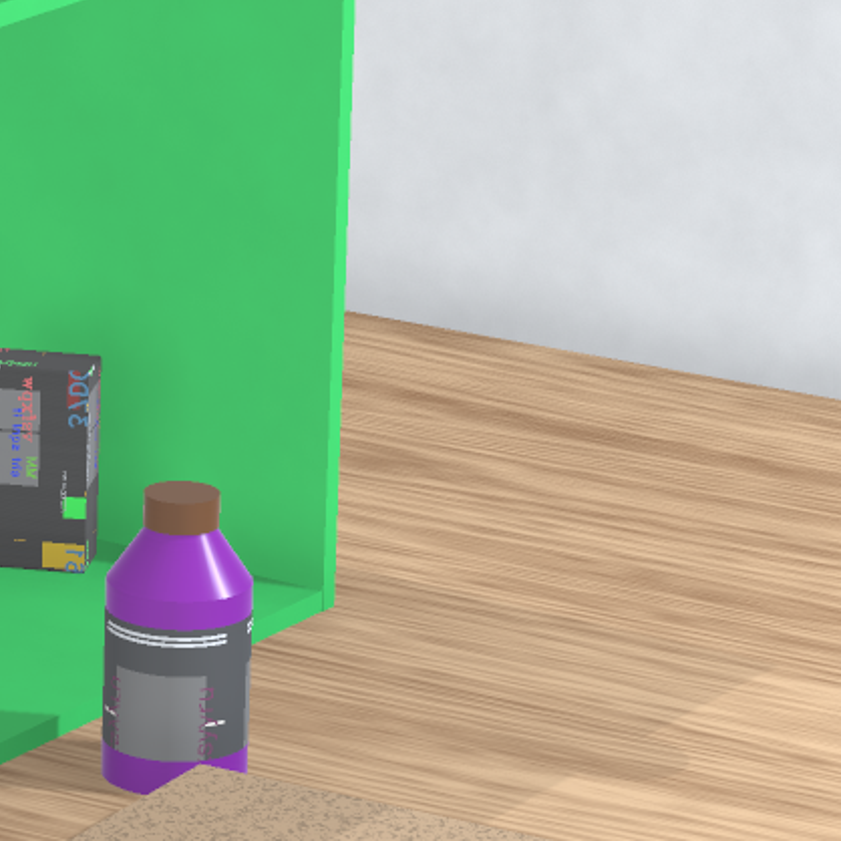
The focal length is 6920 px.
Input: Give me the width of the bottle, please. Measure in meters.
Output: 0.06 meters
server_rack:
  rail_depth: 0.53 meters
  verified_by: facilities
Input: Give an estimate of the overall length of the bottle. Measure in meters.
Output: 0.12 meters
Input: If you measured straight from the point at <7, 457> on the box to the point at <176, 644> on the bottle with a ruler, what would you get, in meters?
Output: 0.26 meters
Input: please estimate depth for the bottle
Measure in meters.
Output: 2.7 meters
